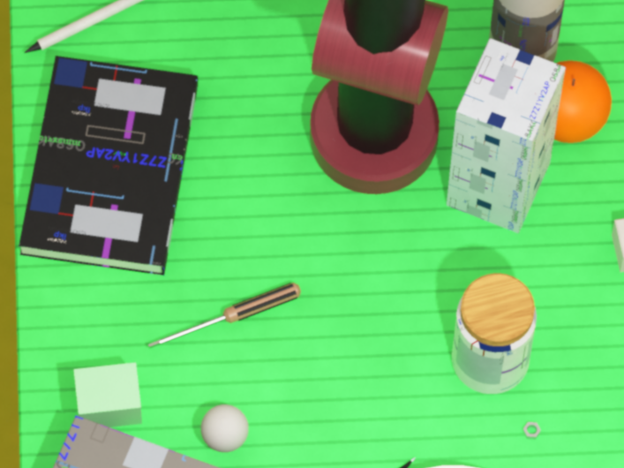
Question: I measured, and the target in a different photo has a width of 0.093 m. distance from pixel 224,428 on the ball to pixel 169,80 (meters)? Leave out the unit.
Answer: 0.33

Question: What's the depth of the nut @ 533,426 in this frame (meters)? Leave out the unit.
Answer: 3.32

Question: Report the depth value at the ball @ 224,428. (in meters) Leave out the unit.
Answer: 3.28

